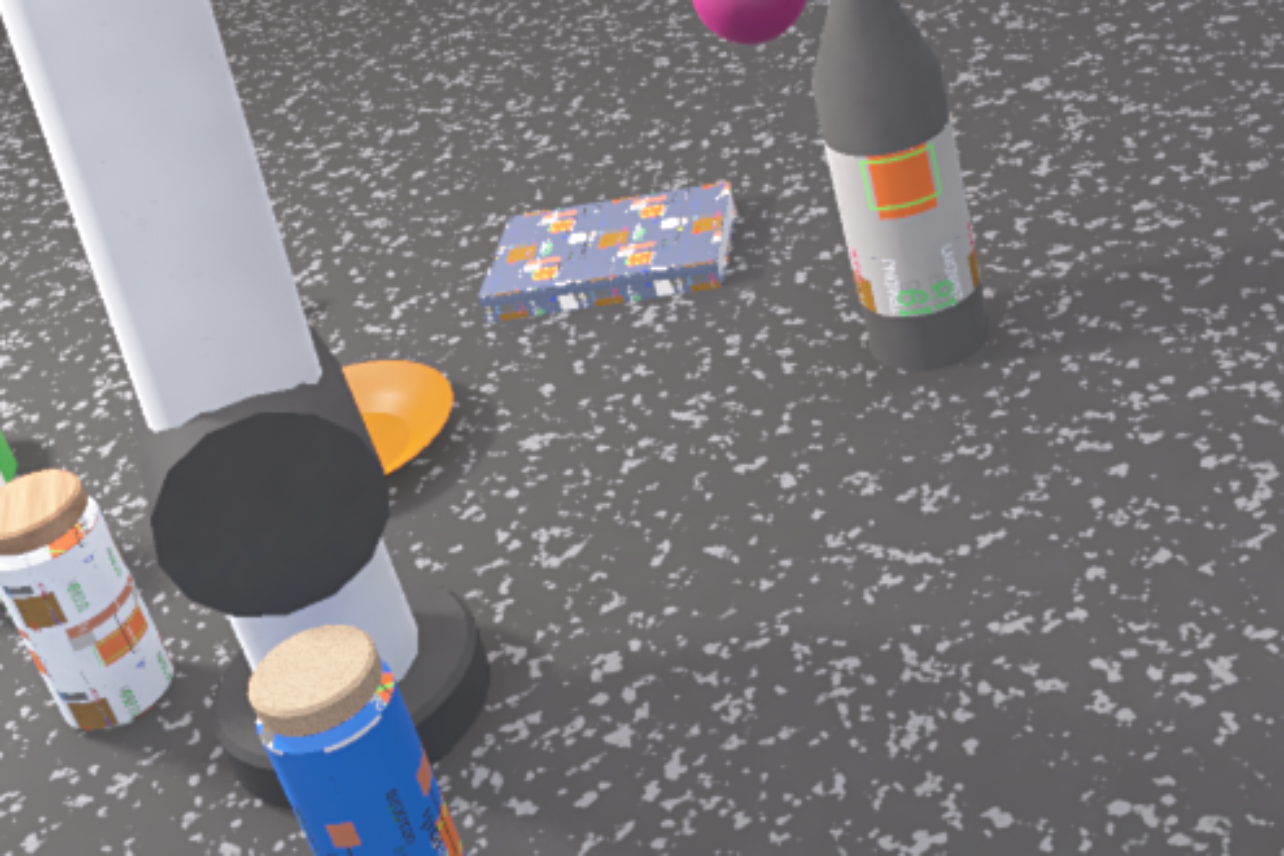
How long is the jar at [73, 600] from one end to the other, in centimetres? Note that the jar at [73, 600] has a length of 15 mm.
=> I think there's been a mix-up: it looks like 14.6 cm, not 15 mm.
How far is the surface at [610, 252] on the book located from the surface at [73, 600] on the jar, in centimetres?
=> 47.4 cm.
